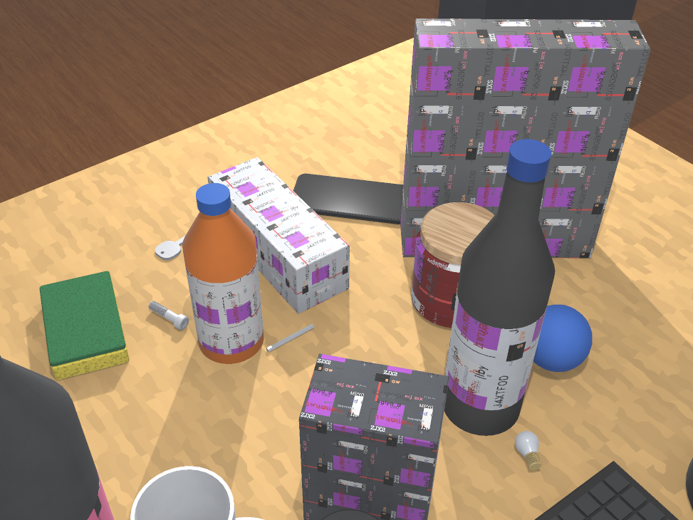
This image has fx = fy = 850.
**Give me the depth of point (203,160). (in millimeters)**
1100mm

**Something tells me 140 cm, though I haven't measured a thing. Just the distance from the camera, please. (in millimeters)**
1100mm

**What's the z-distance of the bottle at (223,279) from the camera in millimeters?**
773mm

